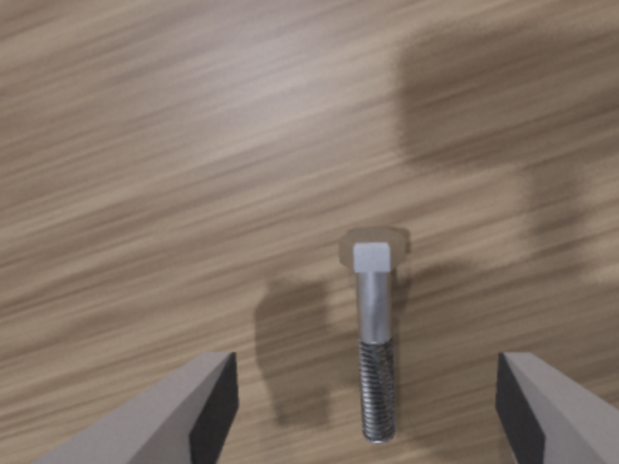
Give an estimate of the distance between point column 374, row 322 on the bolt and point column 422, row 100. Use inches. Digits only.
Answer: 2.4
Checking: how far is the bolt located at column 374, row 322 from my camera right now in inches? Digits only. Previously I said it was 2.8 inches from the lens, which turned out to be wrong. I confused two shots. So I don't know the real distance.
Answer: 5.2
